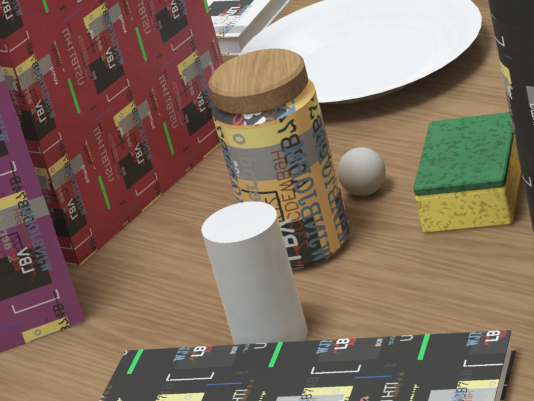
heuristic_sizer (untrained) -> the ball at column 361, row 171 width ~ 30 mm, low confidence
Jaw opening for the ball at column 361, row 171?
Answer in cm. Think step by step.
Distance from the camera ≈ 124.4 cm
Endpoints: (344, 188), (378, 154)
Size in pixels = sqrt((378 - 344)^2 + (188 - 154)^2) = 48 px
Focal length ≈ 1940 px
Actual size = distance from the camera * size in pixels / focal length = 124.4 * 48 / 1940 = 3.1 cm
